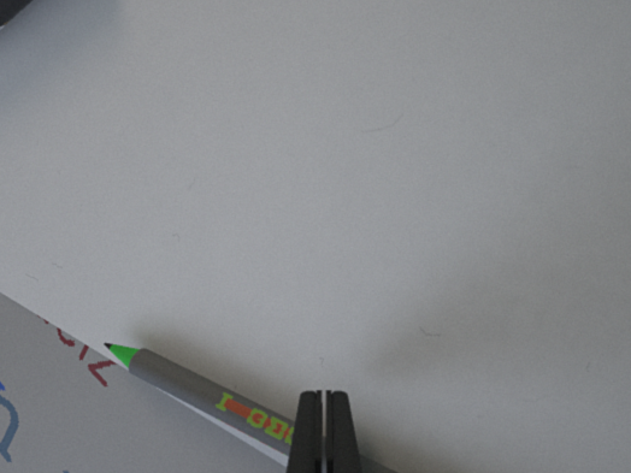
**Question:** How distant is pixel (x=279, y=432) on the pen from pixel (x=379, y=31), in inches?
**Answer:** 4.4

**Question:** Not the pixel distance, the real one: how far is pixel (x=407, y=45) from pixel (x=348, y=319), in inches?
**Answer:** 2.9

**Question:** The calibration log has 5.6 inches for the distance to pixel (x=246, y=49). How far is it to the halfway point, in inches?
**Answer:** 2.8

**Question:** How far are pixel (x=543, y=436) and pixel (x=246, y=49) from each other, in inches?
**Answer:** 5.3

